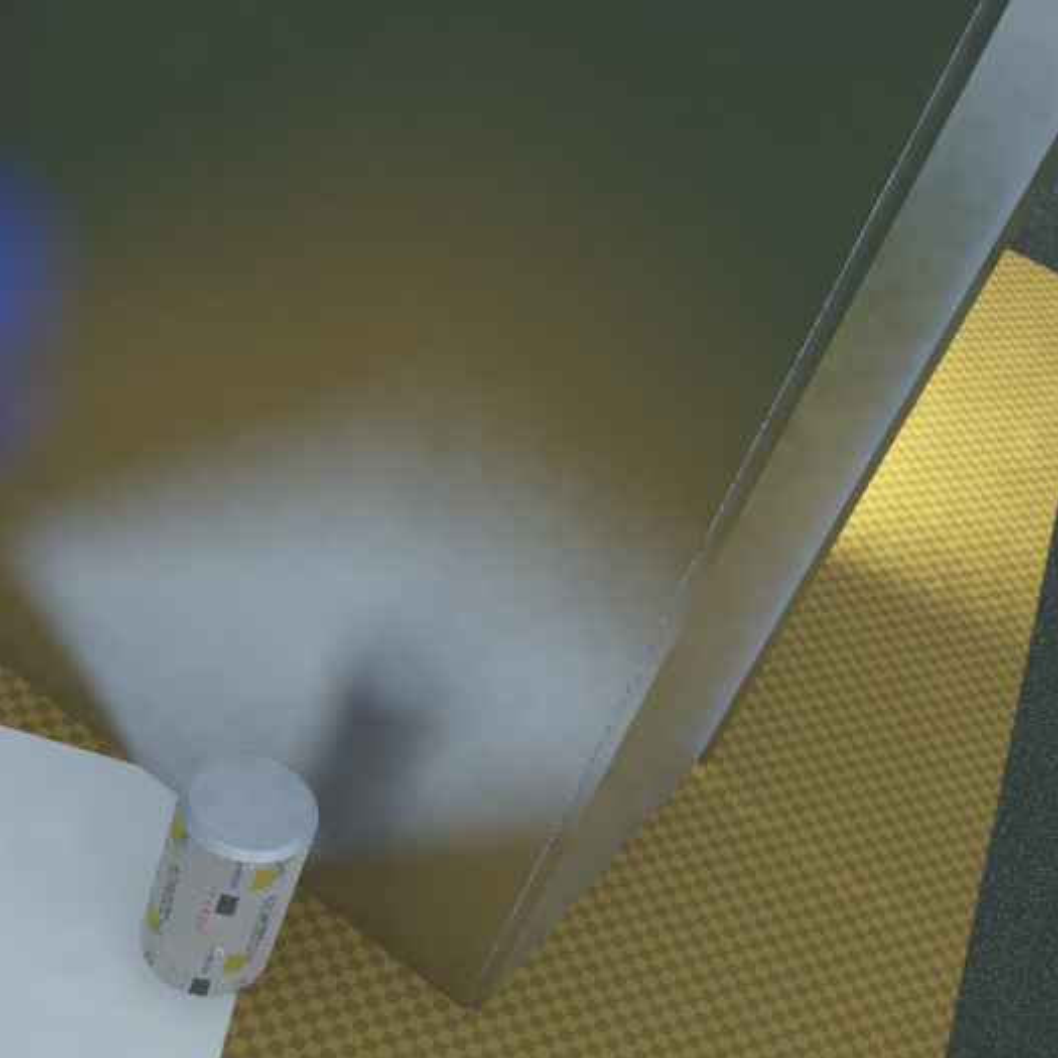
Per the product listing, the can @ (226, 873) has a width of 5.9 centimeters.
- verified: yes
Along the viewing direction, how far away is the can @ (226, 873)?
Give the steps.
True span = 5.9 cm (from the question)
Opposite edges: (163, 853), (291, 896)
Span in pixels = √((291 - 163)² + (896 - 853)²) = 135 px
Focal length ≈ 1950 px
Depth = focal length × true span / span in pixels = 1950 × 5.9 / 135 = 85.2 cm
